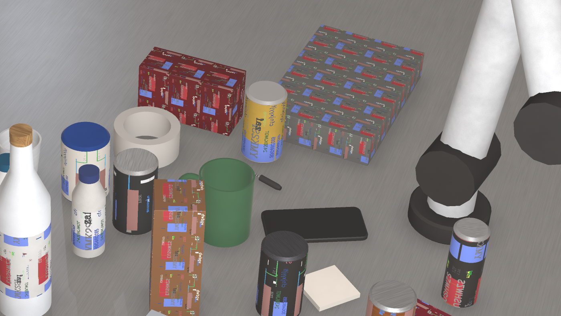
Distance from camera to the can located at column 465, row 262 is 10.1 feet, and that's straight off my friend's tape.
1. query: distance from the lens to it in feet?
10.1 feet
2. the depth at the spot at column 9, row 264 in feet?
about 9.7 feet
